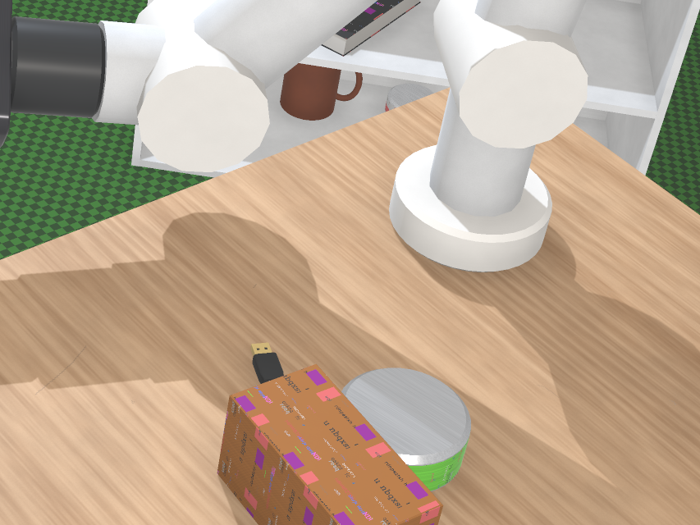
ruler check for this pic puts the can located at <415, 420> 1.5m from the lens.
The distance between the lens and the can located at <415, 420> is 1.5m.
